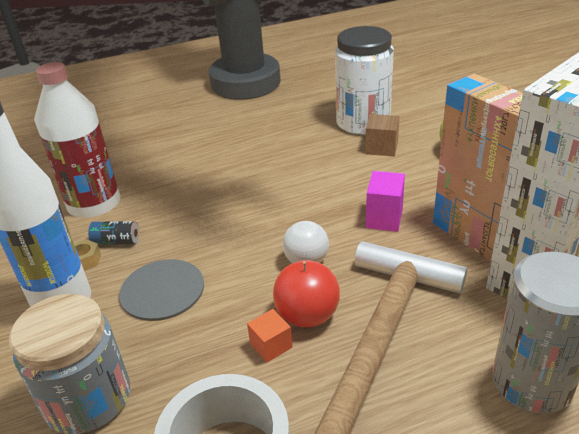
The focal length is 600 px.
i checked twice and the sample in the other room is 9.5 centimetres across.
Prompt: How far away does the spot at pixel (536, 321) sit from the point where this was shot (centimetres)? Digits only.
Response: 42.8

